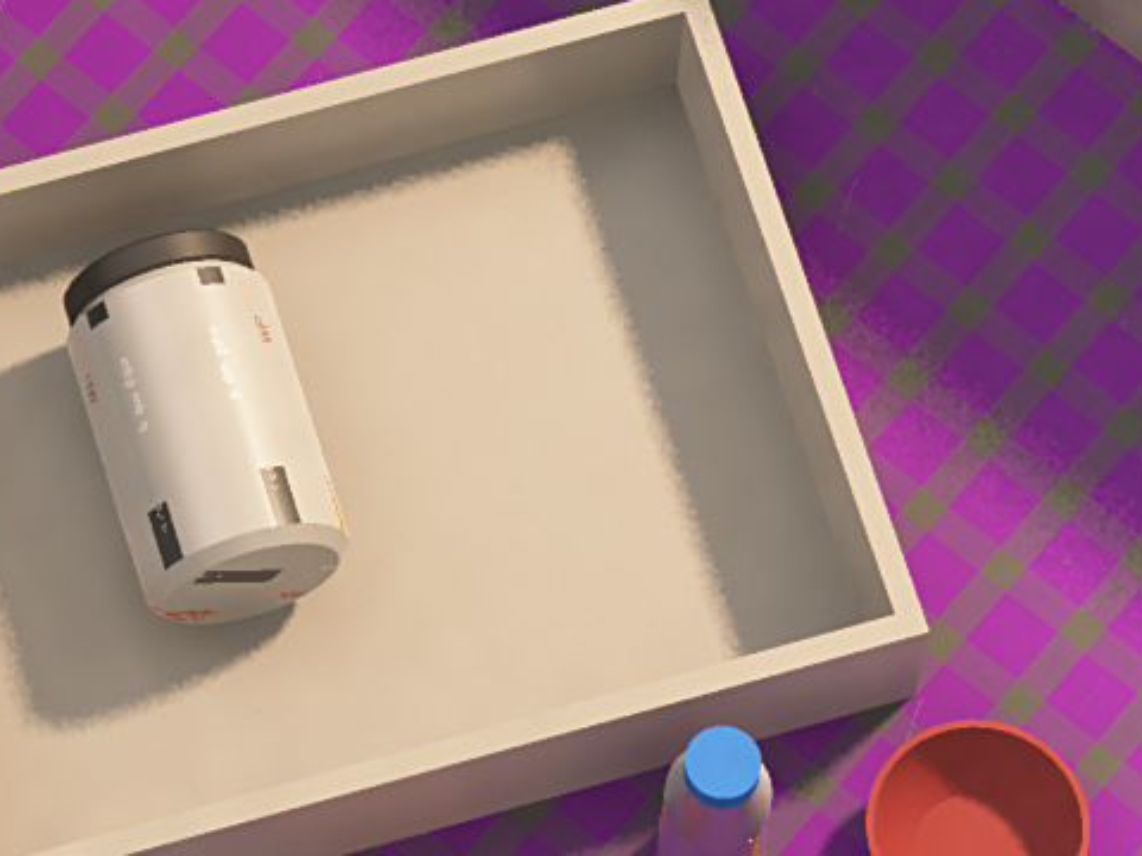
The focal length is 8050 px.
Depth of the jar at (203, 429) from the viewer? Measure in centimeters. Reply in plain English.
About 325 cm.
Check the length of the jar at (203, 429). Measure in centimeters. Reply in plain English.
Around 16 cm, longest side.
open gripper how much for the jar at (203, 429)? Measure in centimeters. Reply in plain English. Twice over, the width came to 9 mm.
I think there's been a mix-up: it looks like 9 cm, not 9 mm.
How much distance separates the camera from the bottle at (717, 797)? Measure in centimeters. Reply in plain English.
Roughly 316 cm.
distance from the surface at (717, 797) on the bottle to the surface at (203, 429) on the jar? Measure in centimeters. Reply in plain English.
About 26 cm.
